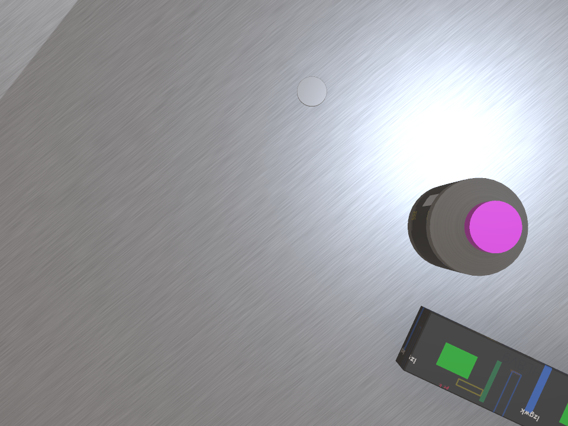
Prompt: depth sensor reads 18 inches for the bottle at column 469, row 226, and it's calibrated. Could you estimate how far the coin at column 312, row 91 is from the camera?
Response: Around 23.1 inches

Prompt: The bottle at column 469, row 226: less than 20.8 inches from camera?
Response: Yep

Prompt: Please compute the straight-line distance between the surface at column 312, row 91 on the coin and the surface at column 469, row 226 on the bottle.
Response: Around 7.2 inches

